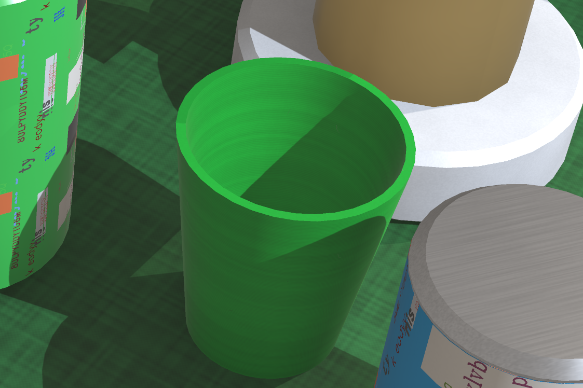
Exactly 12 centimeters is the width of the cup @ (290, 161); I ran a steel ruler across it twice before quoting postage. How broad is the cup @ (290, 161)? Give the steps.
Actual size = 12.0 cm (from the question)
There's nothing to calculate: the width is 12.0 cm.
